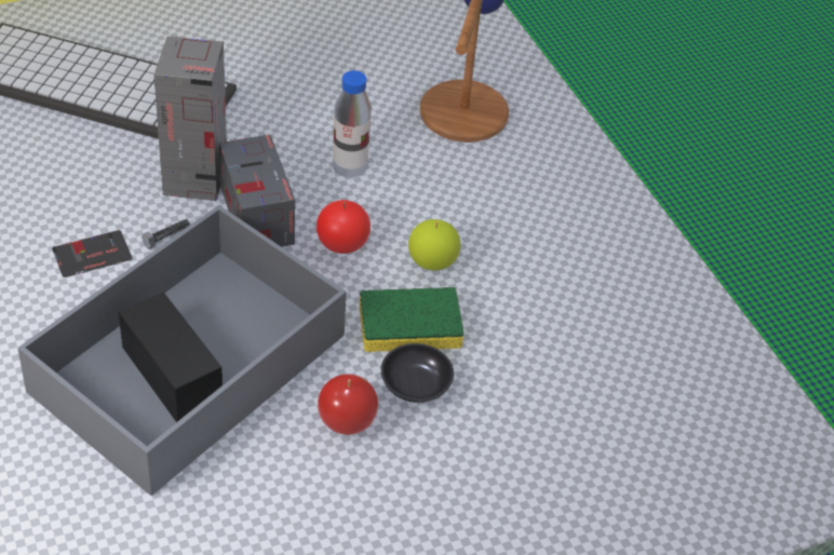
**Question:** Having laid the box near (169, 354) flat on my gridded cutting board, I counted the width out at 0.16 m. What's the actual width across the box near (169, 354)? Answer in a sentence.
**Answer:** Measured across, the box near (169, 354) comes to 0.16 m.

